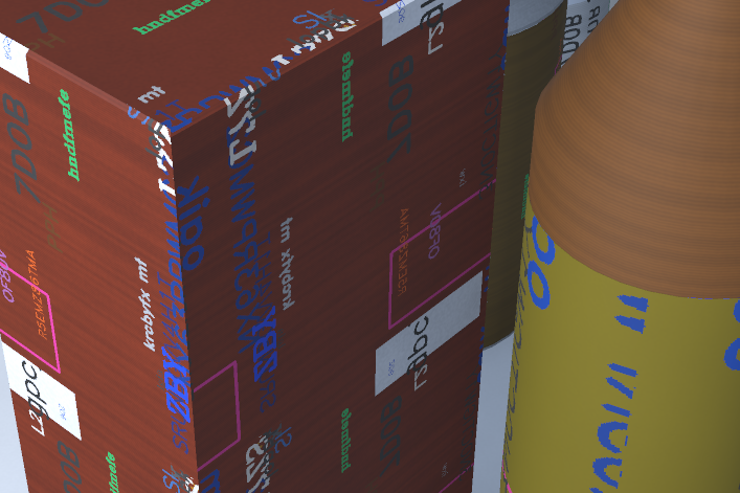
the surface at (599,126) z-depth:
0.3 meters
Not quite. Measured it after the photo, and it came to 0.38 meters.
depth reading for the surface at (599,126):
0.38 meters
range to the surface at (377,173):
0.37 meters
